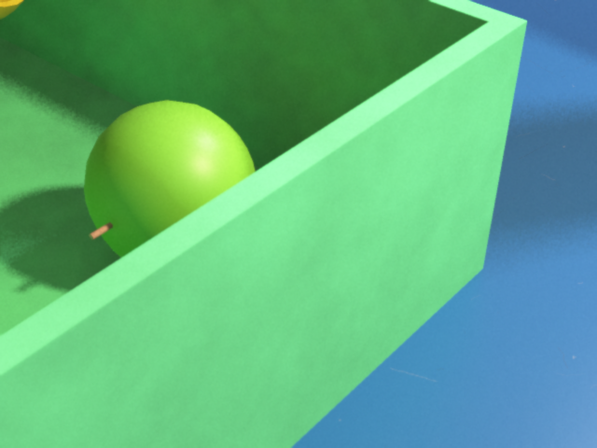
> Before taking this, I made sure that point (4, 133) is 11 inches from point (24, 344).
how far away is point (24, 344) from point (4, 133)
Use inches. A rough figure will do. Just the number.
11
